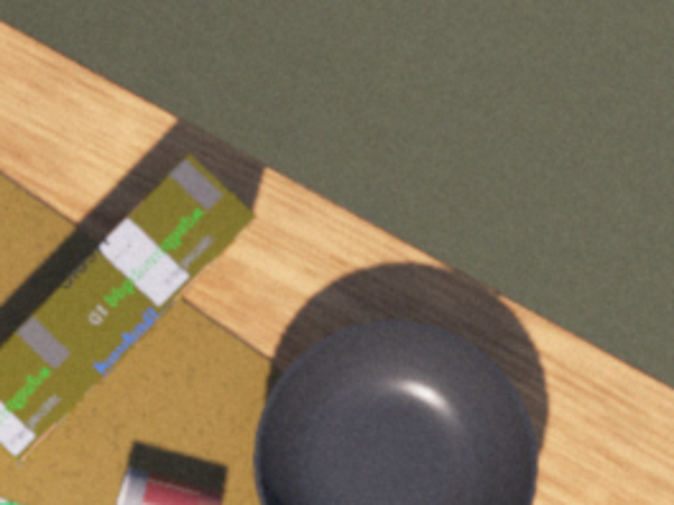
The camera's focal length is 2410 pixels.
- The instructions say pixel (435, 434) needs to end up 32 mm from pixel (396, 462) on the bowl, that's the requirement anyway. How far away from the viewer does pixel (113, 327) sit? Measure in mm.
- Roughly 1189 mm
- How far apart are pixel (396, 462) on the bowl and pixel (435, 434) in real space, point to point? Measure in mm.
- Roughly 24 mm
